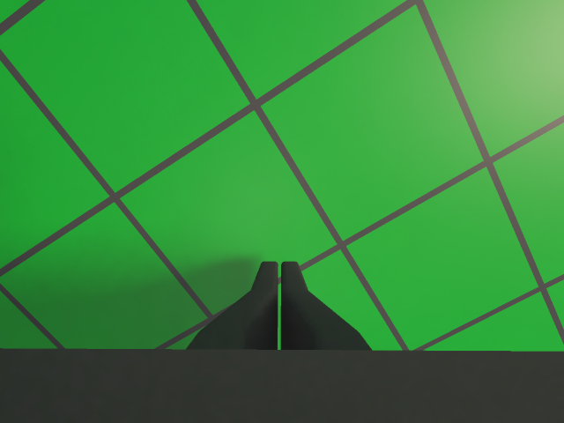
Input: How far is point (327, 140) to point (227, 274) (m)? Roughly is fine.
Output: ~0.06 metres
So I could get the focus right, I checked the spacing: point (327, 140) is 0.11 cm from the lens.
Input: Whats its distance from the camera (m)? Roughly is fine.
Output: Roughly 0.11 metres. The 0.11 cm figure must have the wrong number or unit.
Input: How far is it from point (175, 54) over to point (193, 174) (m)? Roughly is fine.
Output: ~0.04 metres
